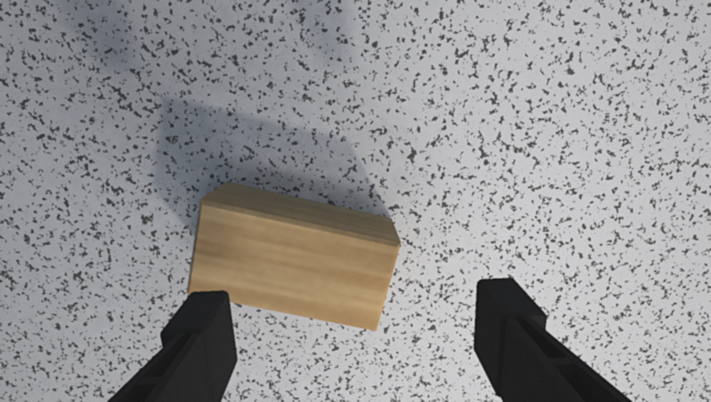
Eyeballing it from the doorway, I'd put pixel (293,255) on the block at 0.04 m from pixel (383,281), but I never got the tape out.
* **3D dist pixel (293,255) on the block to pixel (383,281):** 0.03 m
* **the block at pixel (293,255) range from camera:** 0.12 m
